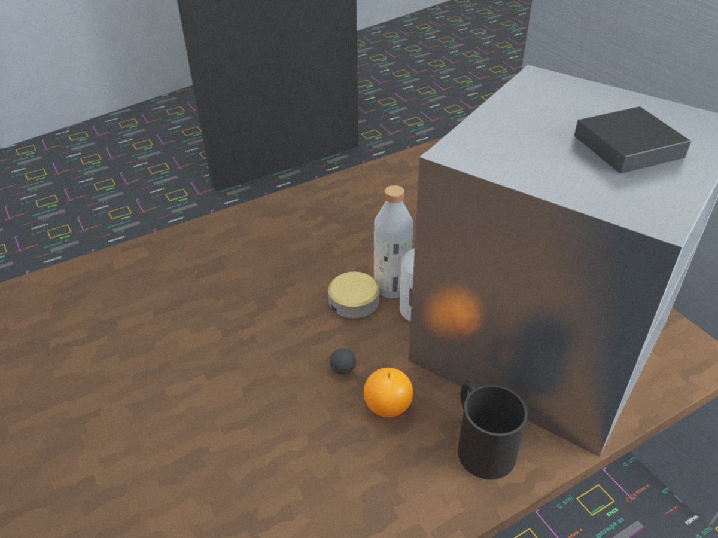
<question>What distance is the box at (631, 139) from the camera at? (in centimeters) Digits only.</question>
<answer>77.6</answer>
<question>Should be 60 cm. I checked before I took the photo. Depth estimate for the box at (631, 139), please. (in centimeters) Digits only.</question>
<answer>60</answer>
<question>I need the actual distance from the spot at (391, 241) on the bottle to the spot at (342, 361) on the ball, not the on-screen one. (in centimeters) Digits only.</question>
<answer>16</answer>
